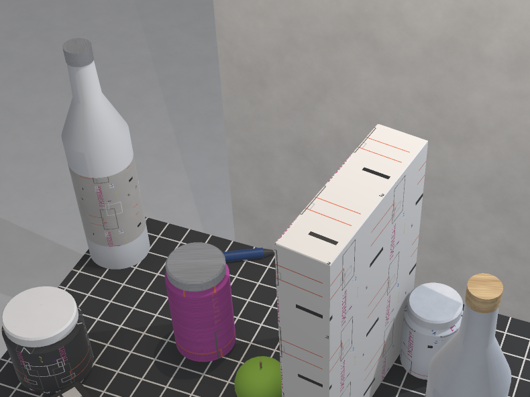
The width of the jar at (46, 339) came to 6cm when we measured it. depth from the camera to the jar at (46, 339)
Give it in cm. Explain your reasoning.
True span ≈ 6.0 cm, as given
Edges: (8, 353), (85, 325)
Span in pixels = sqrt((85 - 8)^2 + (353 - 325)^2) = 82 px
Focal length ≈ 970 px
Distance from the camera = focal length * true span / span in pixels = 970 * 6.0 / 82 = 71.0 cm
